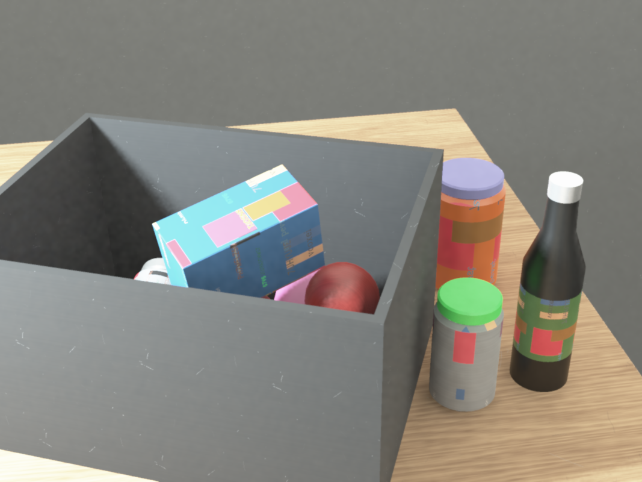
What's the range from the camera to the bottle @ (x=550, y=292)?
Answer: 34.6 inches
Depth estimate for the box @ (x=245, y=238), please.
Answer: 30 inches
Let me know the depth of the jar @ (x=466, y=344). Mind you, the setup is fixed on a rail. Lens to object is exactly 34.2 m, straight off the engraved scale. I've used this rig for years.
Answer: 34.2 m can't be right. It looks like about 34.2 inches.
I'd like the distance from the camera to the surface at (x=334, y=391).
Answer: 28.7 inches
